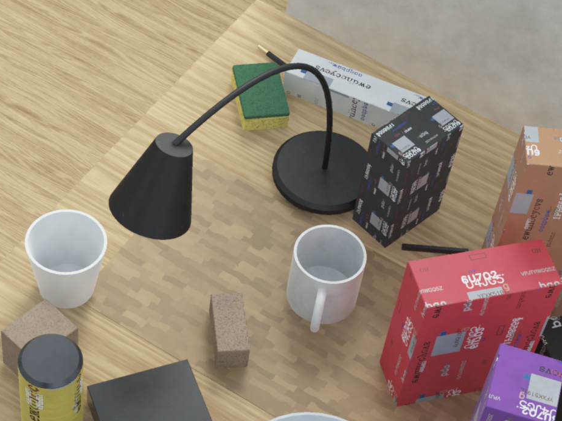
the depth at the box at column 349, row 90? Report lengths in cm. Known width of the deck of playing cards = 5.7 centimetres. The box at column 349, row 90 is at a depth of 193 cm.
